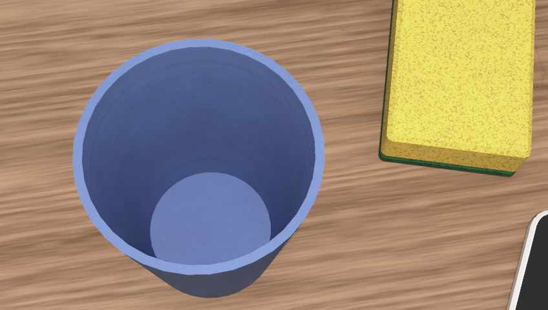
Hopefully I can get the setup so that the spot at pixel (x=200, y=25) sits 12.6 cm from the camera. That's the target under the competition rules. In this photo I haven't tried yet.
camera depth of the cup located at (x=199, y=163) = 37.5 cm.
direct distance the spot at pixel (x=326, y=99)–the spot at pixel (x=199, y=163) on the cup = 6.6 cm.
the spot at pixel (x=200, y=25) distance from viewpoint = 41.3 cm.
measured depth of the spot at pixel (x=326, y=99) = 40.2 cm.
